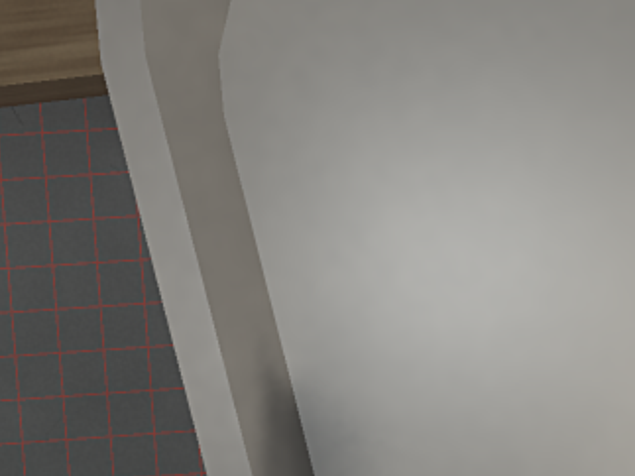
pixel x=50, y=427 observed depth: 6 inches
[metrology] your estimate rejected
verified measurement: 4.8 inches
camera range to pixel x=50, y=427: 4.8 inches
